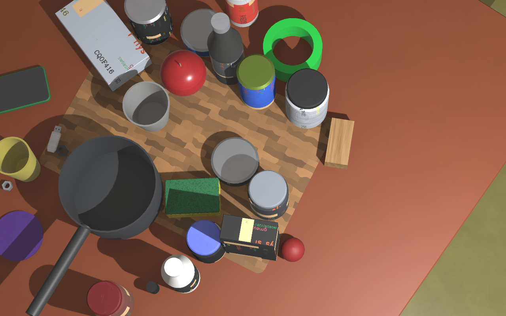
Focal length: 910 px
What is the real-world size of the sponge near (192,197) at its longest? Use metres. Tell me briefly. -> I'd say 0.1 m.
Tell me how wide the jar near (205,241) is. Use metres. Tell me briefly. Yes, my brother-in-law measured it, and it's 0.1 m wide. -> No need to estimate: it's 0.1 m.
